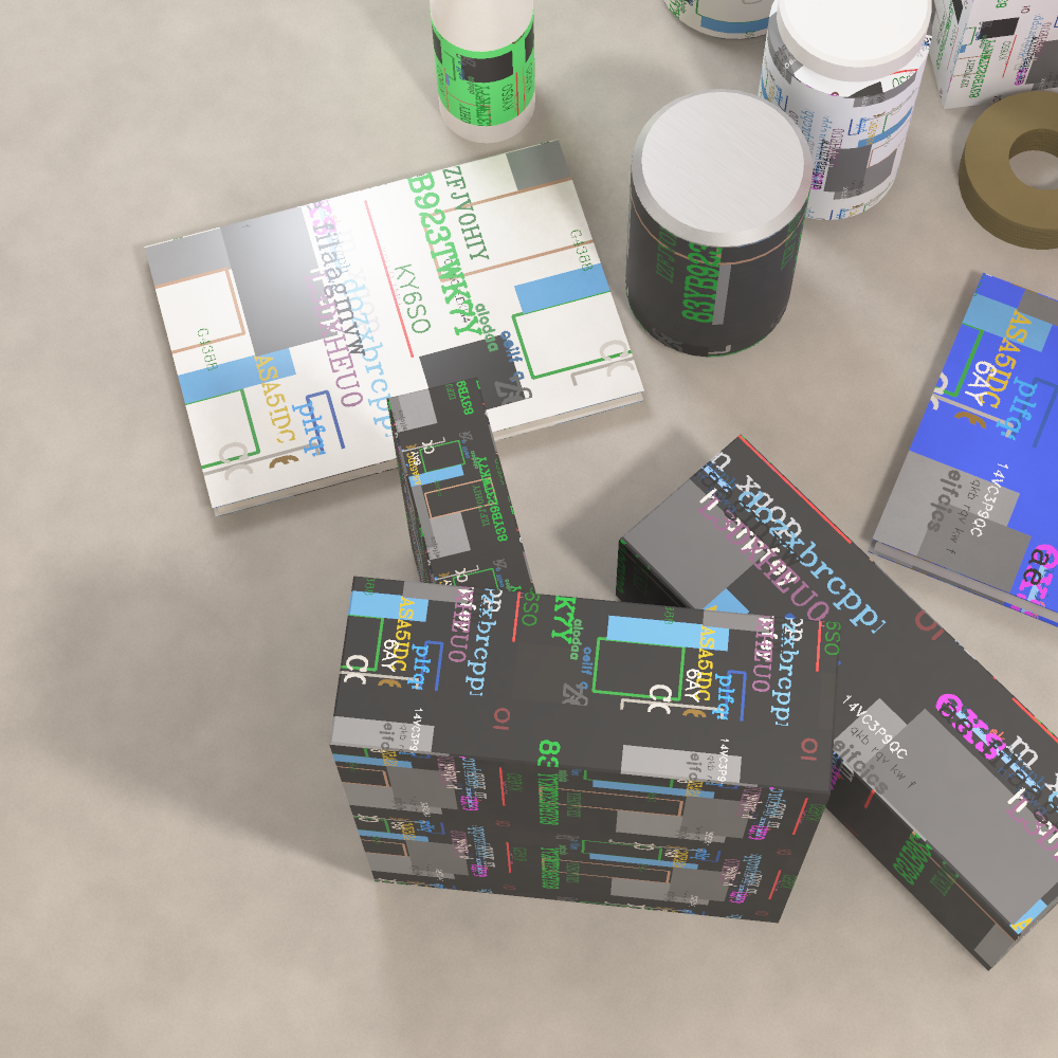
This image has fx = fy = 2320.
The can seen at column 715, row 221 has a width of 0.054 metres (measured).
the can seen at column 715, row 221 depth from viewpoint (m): 0.698
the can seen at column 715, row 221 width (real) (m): 0.054
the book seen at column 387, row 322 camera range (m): 0.77
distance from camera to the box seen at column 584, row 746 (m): 0.569
